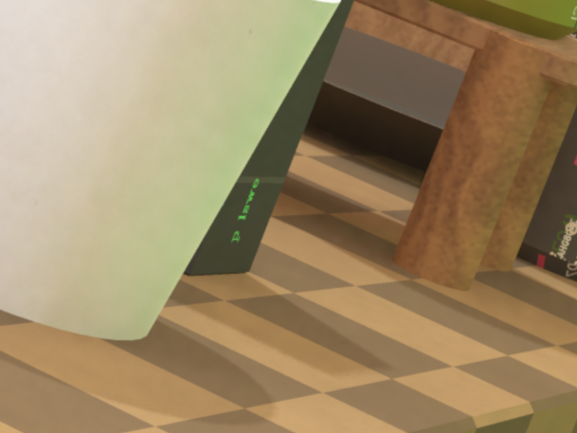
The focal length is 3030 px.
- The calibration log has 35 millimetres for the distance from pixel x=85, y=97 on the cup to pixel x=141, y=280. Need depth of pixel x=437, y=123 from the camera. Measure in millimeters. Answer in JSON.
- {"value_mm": 925}
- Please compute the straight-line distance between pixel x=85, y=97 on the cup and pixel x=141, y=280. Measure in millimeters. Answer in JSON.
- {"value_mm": 35}
